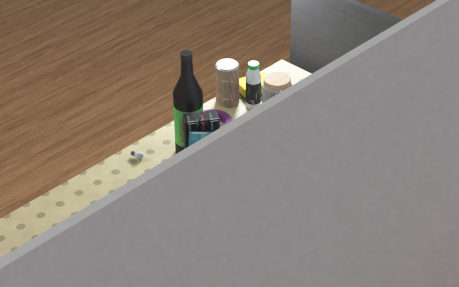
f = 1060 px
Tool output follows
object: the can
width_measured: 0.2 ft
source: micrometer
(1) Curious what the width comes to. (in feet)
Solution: 0.2 ft
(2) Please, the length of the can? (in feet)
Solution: Approx. 0.4 ft
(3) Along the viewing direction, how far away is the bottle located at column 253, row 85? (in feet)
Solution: Approx. 9.1 ft
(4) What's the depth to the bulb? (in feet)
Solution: Approx. 8.6 ft
